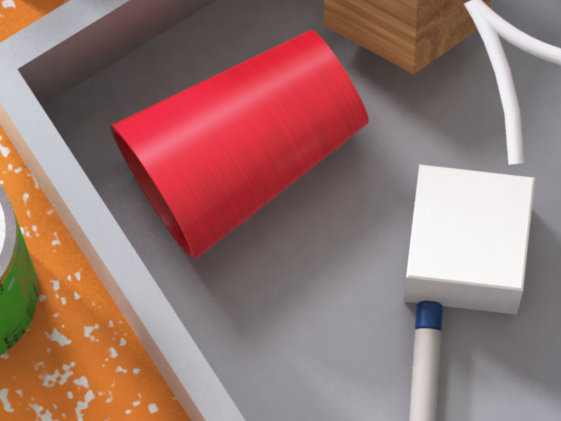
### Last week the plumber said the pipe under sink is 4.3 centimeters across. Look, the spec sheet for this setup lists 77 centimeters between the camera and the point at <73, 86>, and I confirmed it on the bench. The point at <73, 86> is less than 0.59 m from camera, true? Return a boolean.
False

